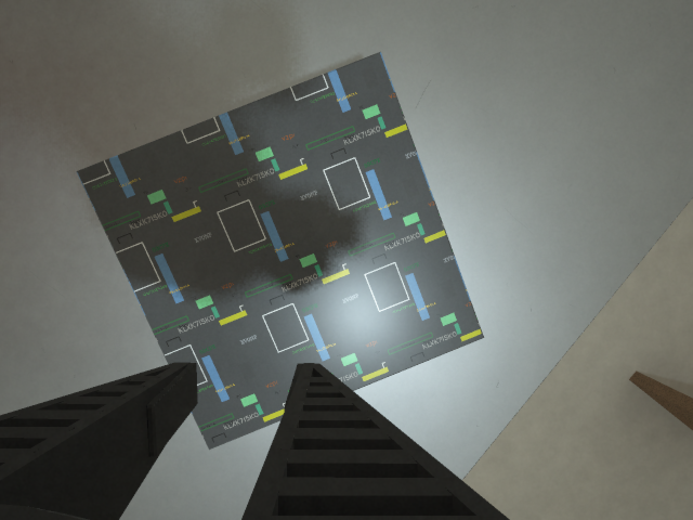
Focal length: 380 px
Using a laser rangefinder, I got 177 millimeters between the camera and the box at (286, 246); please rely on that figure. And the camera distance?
That's 177 millimeters.

